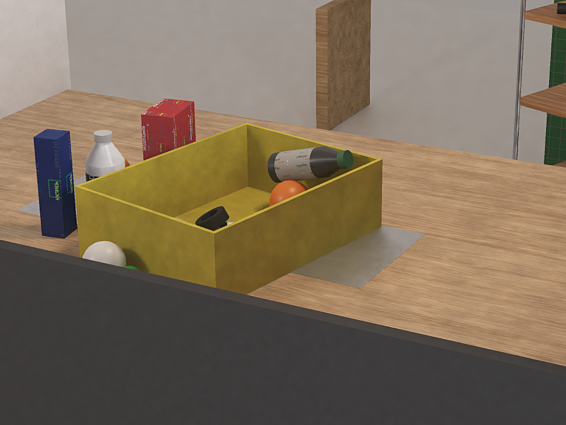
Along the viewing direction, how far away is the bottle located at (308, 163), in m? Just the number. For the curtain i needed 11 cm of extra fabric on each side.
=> 2.24
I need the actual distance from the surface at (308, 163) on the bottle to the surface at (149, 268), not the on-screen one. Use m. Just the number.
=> 0.34
